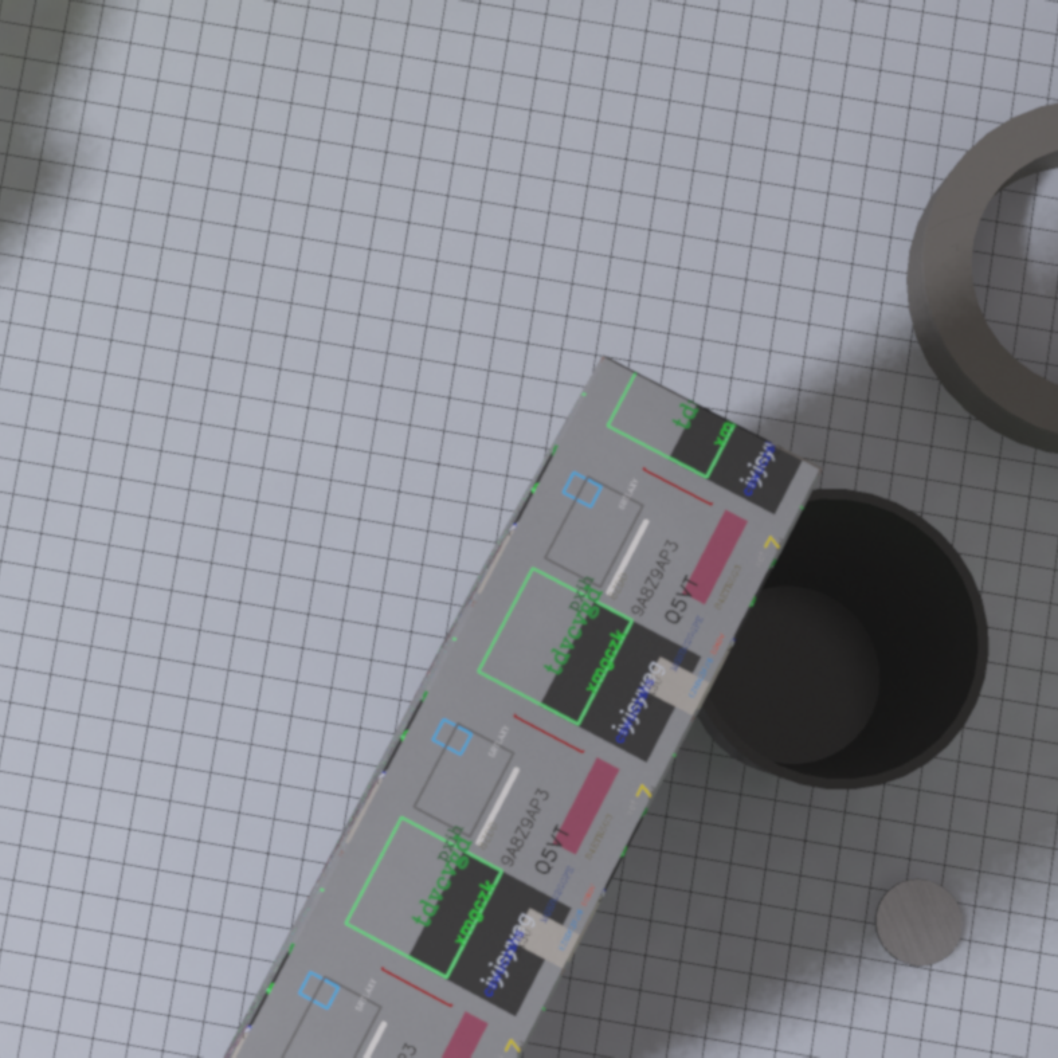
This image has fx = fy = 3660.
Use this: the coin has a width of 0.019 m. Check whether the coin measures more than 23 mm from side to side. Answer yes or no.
no
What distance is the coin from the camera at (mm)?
797 mm
